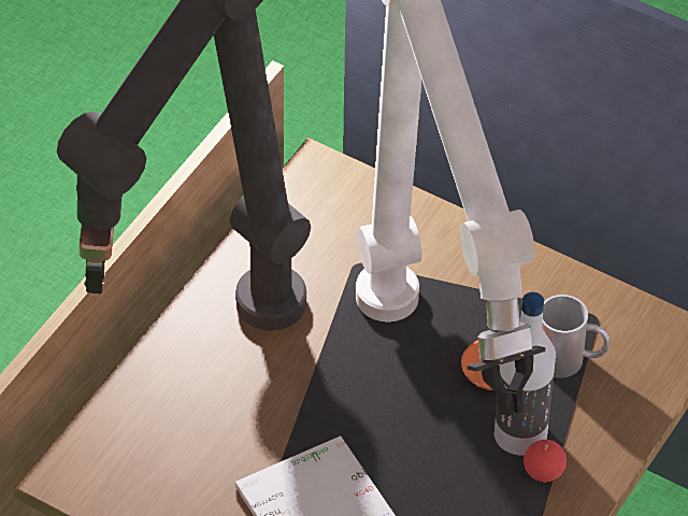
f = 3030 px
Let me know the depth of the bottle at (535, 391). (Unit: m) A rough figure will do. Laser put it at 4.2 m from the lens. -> 4.2 m
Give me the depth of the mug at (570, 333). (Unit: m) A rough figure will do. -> 4.3 m
